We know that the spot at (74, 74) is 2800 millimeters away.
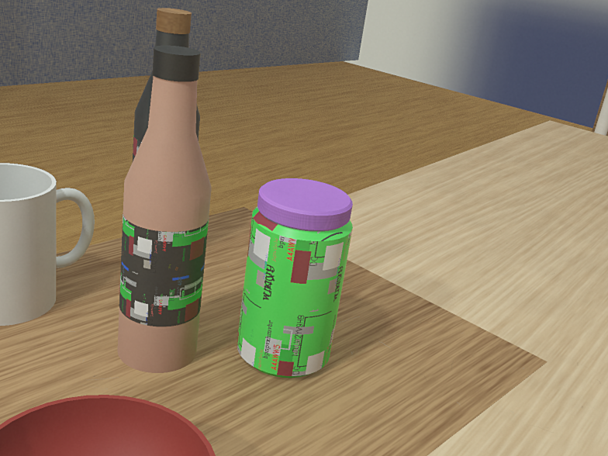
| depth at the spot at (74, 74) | 2800 millimeters |
